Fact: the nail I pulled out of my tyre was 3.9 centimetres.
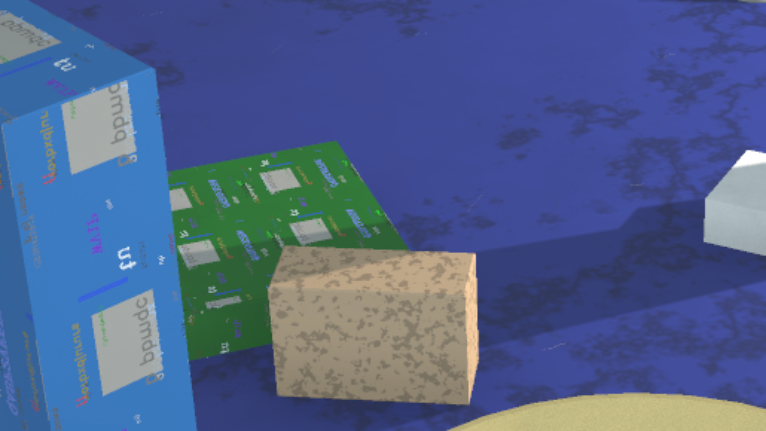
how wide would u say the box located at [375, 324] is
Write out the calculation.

Depth ~ 93.3 cm
Opposite edges: (271, 321), (476, 329)
Size in the image = sqrt((476 - 271)**2 + (329 - 321)**2) = 205 px
Focal length ~ 2190 px
True size = depth * size in the image / focal length = 93.3 * 205 / 2190 = 8.7 cm
